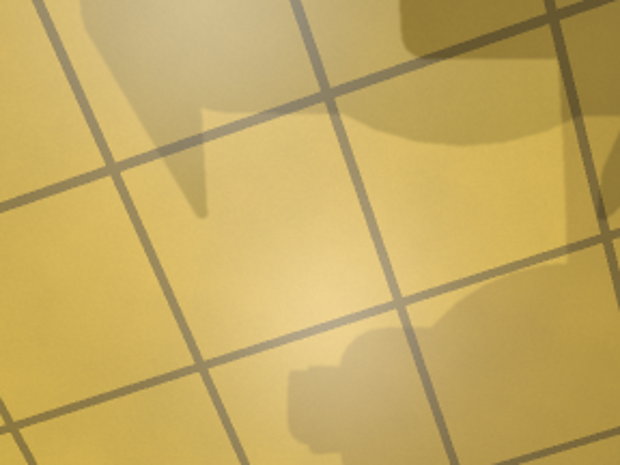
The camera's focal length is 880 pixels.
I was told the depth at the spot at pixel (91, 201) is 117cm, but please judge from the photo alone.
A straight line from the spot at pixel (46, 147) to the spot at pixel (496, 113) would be 10.1cm long.
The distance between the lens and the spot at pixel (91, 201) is 20.8cm.
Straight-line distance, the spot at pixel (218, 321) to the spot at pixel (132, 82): 5.8cm.
